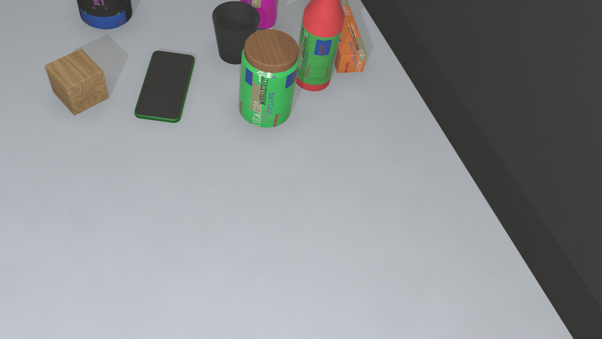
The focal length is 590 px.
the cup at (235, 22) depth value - 966 millimetres
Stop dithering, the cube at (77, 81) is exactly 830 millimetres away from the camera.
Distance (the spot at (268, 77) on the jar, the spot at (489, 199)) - 608 millimetres
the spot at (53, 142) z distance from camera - 836 millimetres
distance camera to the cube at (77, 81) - 830 millimetres
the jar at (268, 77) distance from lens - 806 millimetres
